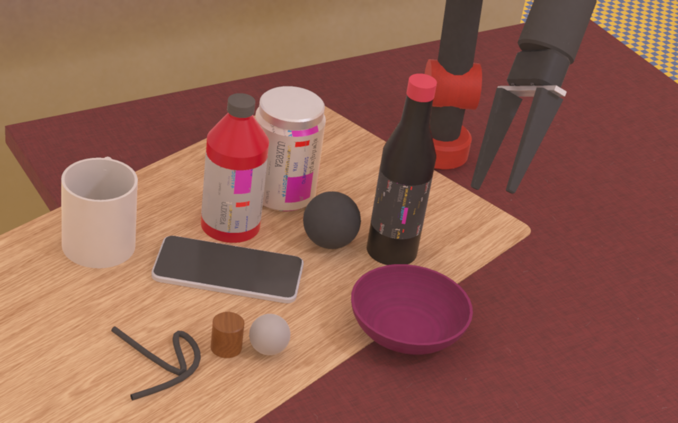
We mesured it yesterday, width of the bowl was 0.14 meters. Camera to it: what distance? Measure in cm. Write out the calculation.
Real size ≈ 14.0 cm (from the question)
Endpoints: (351, 296), (470, 322)
Size in the image = √((470 − 351)² + (322 − 296)²) = 122 px
Focal length ≈ 1320 px
Distance = focal length × real size ÷ size in the image = 1320 × 14.0 ÷ 122 = 151.5 cm
